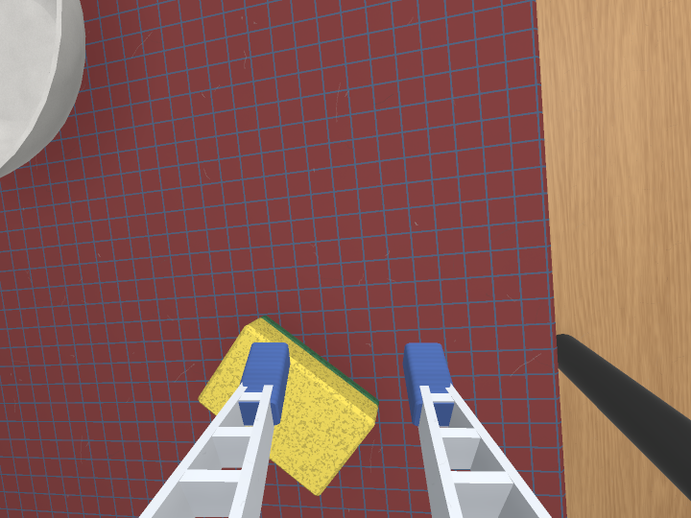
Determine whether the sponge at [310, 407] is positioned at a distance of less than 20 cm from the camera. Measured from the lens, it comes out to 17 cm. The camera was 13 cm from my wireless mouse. Yes
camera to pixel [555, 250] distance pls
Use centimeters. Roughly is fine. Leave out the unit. 85
